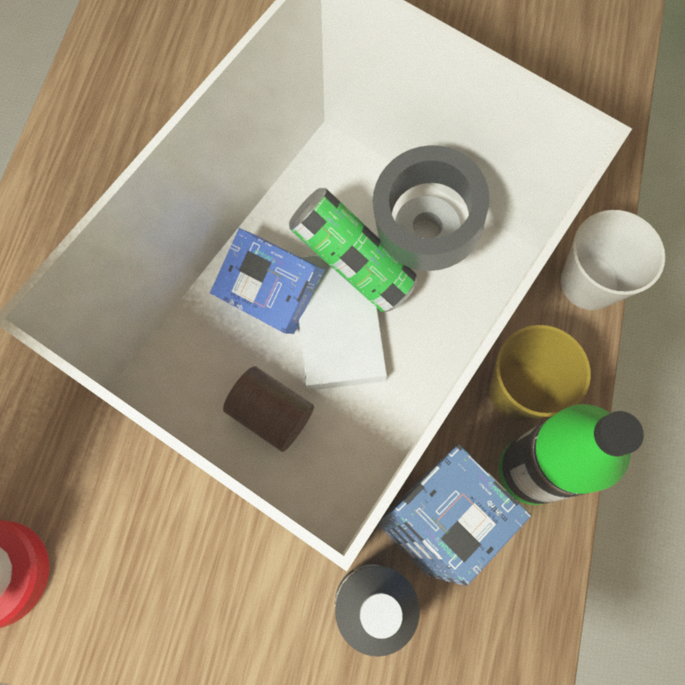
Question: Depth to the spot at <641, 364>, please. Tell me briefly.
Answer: Roughly 1.565 meters from the viewpoint.

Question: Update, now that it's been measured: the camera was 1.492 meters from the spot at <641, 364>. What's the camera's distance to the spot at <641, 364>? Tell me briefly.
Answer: No need to estimate: it's 1.492 meters.

